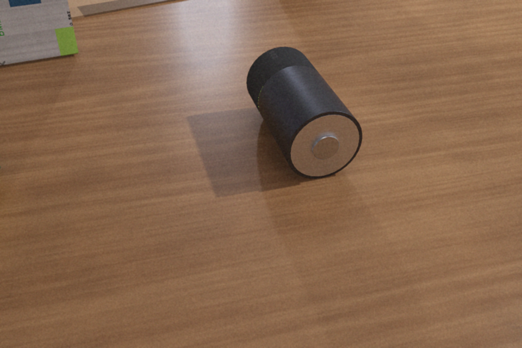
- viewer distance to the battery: 22.6 centimetres
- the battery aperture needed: 3.2 centimetres
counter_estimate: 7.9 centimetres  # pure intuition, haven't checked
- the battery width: 3.2 centimetres
